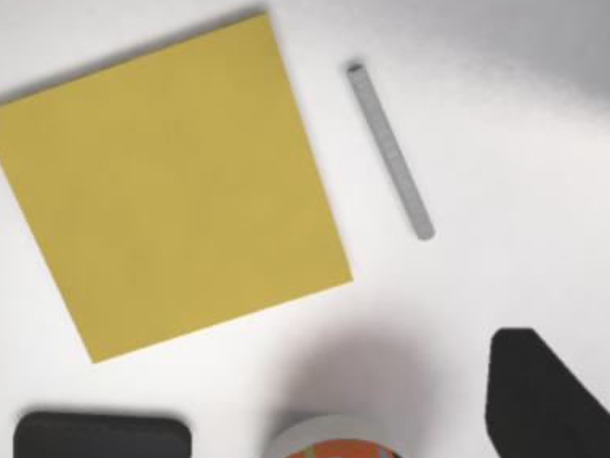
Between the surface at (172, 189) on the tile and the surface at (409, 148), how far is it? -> Close to 8.8 cm.
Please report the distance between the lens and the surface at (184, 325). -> Estimated at 28.8 cm.
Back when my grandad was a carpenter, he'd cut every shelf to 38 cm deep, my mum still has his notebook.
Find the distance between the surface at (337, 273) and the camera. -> 28.7 cm.
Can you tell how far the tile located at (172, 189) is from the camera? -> Maybe 26.6 cm.
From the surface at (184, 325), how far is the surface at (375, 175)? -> Straight line: 9.2 cm.
